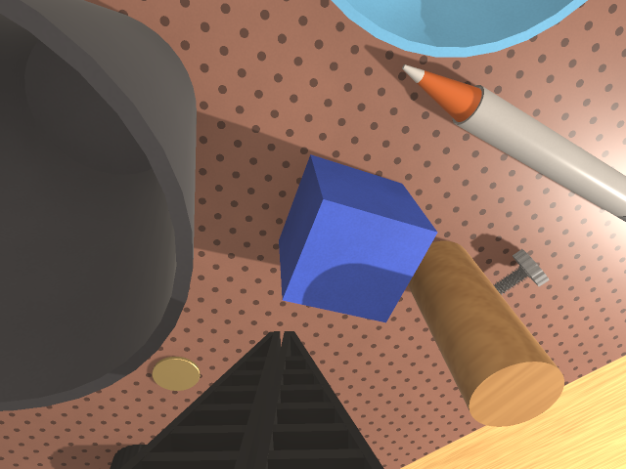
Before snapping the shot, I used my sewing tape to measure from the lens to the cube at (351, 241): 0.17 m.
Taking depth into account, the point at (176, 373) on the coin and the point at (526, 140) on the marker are 0.24 m apart.
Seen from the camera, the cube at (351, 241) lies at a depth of 0.17 m.
